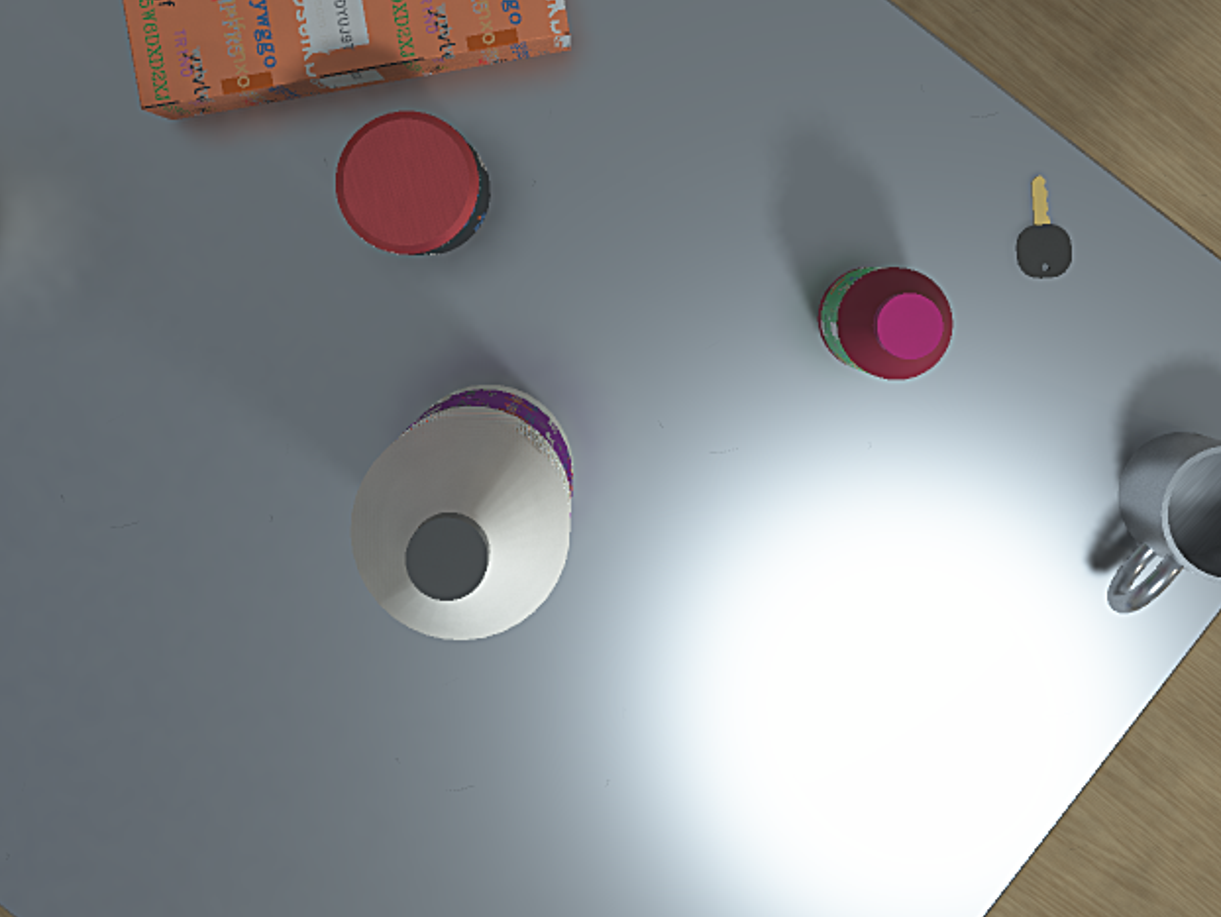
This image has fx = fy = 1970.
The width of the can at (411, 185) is 0.07 m.
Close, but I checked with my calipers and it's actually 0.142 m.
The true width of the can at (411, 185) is 0.142 m.
